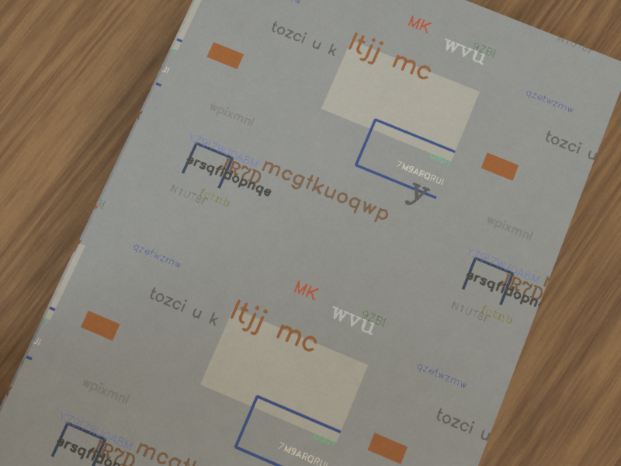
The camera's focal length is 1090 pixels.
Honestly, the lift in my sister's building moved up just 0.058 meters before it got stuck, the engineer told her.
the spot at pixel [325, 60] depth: 0.342 meters
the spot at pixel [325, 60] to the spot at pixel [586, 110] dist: 0.083 meters
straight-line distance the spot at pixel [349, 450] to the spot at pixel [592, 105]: 0.131 meters
